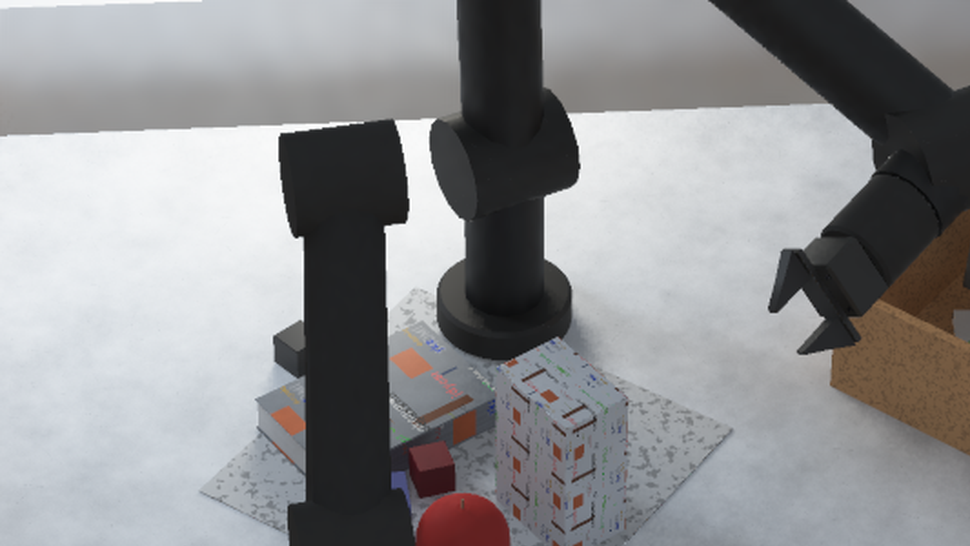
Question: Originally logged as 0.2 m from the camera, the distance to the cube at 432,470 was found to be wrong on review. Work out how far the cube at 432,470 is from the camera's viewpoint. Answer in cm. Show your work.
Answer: Physical span ~ 4.1 cm
Endpoints: (410, 474), (454, 464)
Span in pixels = sqrt((454 - 410)**2 + (474 - 464)**2) = 45 px
Focal length ~ 4160 px
Depth = focal length * physical span / span in pixels = 4160 * 4.1 / 45 = 379.0 cm
